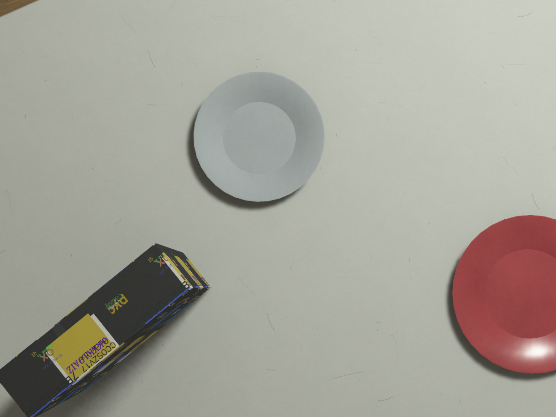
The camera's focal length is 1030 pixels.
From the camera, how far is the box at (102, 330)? Relative to the camera, the box at (102, 330) sits at a depth of 97.5 cm.
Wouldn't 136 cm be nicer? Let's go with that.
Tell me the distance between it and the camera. The box at (102, 330) has a depth from the camera of 97.5 cm.
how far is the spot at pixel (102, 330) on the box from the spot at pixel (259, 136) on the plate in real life As the crow flies, the spot at pixel (259, 136) on the plate to the spot at pixel (102, 330) on the box is 39.3 cm.
